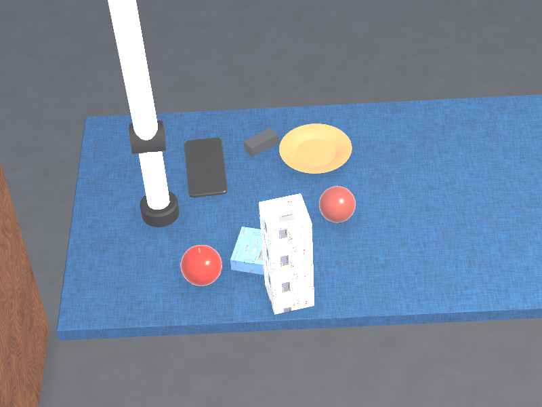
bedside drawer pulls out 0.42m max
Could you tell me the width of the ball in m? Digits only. 0.06
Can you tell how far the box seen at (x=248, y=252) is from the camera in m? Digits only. 2.02
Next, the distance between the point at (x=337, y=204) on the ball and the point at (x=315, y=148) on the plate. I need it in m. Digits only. 0.21
